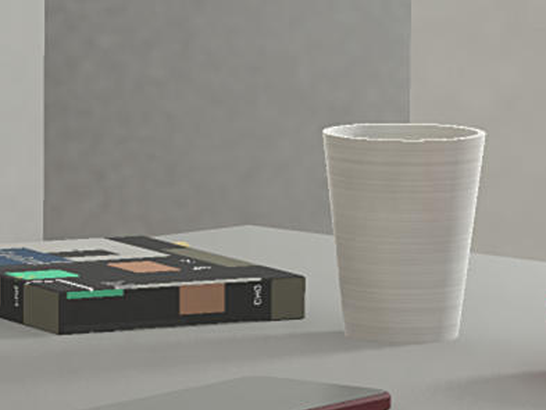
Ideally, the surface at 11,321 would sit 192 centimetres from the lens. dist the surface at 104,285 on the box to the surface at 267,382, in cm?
22

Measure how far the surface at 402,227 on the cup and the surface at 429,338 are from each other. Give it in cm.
5

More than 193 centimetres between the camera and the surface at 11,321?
Yes

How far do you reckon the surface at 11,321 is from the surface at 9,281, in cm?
2

